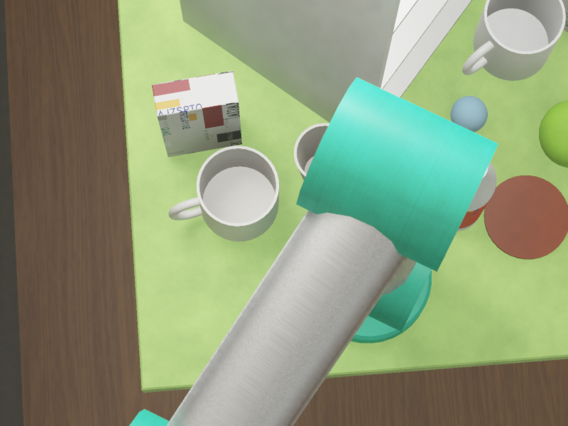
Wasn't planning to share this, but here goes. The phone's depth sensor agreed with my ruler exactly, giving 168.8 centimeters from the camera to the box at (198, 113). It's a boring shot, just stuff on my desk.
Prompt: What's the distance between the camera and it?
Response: That's 168.8 centimeters.

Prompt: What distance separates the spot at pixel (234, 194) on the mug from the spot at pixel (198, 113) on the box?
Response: 16.6 centimeters

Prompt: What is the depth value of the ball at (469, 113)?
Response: The camera is 180.9 centimeters from the ball at (469, 113).

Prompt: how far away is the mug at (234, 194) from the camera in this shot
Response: That's 182.6 centimeters.

